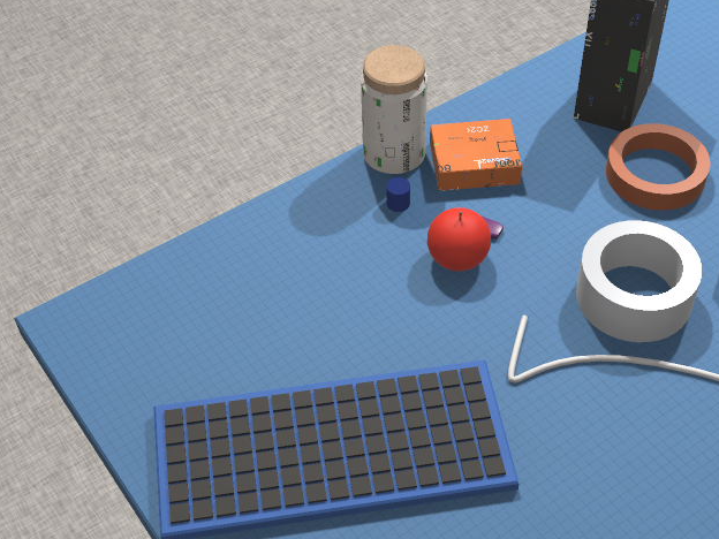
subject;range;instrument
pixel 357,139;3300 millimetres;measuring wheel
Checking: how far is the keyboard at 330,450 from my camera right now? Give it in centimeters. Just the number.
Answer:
140.8
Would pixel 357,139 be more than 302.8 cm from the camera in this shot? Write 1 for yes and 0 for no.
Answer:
1
